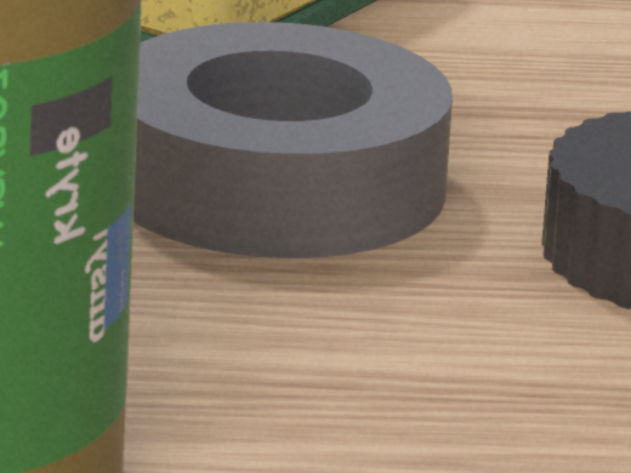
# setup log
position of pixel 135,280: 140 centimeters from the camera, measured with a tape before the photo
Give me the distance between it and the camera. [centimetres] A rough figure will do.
140 centimeters

